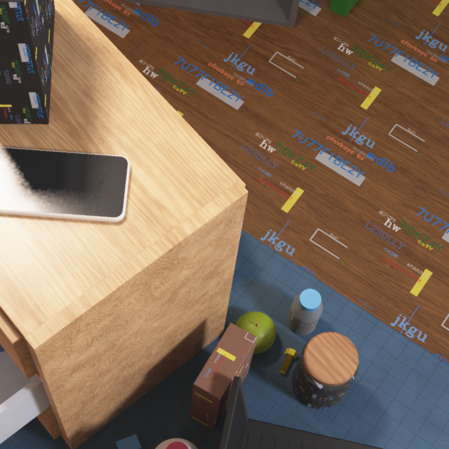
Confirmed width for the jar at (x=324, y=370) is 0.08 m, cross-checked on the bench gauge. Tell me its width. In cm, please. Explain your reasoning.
True span ≈ 8.0 cm (as stated)
Answer: 8.0 cm
